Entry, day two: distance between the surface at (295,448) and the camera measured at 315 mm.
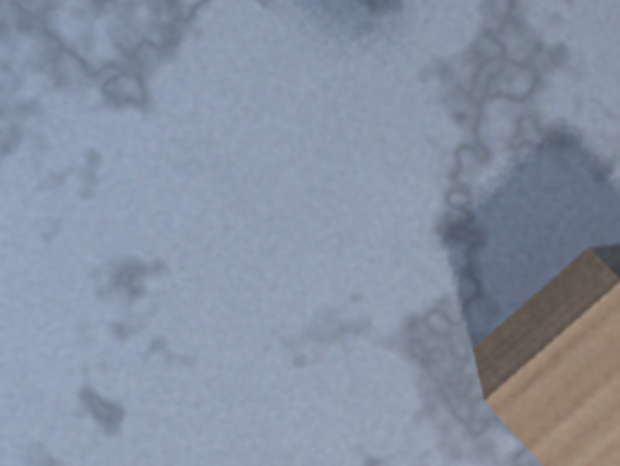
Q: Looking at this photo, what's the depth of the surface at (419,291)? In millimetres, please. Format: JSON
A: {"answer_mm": 303}
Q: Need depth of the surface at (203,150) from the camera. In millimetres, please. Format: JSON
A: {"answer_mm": 302}
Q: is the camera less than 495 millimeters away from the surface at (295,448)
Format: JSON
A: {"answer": true}
